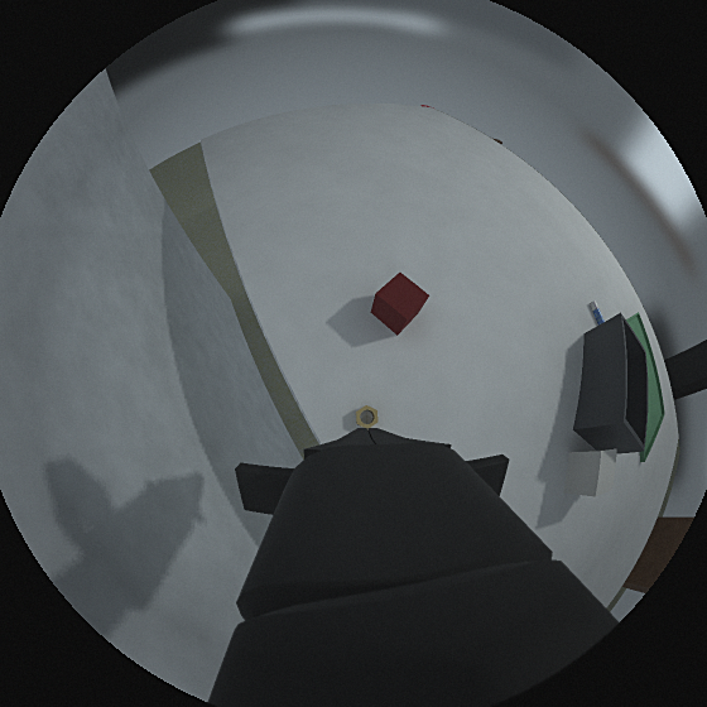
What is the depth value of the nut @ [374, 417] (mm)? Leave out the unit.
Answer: 173
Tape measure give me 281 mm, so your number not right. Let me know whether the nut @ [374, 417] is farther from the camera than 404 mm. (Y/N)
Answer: N.
